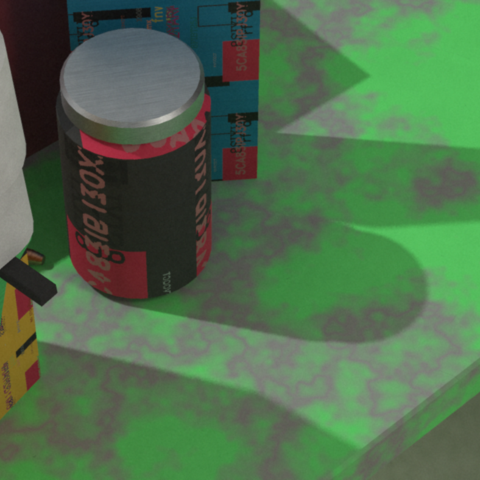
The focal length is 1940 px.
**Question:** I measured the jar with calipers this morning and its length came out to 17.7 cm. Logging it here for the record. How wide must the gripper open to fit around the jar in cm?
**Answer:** About 9.3 cm.

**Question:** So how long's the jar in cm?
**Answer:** 17.7 cm.

